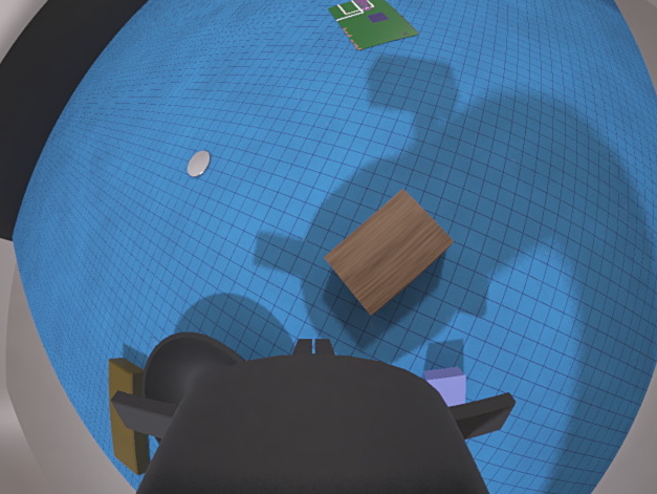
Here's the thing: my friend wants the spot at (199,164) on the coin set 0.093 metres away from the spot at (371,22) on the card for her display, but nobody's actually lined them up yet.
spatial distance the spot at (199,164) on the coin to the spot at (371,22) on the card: 0.186 metres
